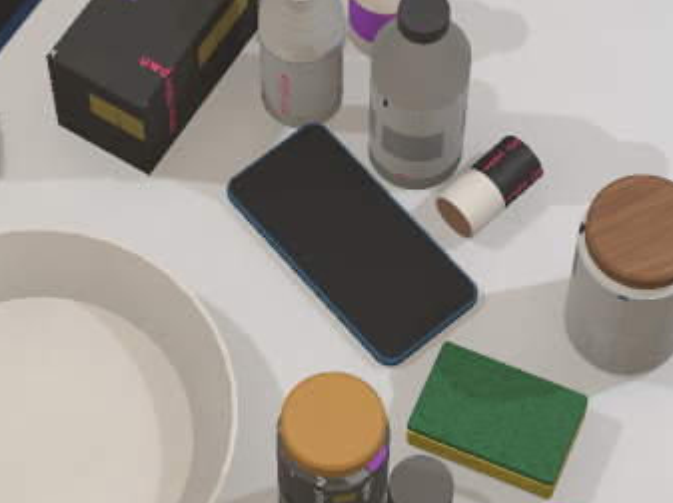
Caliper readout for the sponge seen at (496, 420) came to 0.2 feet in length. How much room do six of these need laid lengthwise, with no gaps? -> It works out to 1.2 feet.
